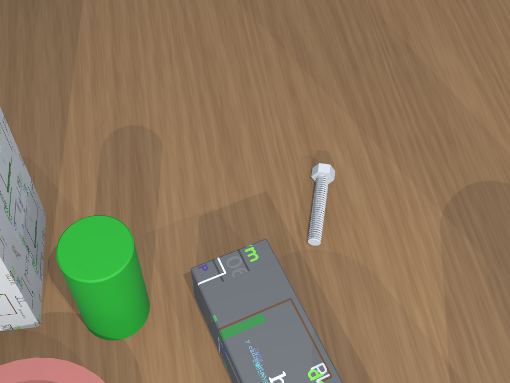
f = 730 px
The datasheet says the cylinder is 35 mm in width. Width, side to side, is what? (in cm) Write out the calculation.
Real size = 3.5 cm, as given
There's nothing to calculate: the width is 3.5 cm.
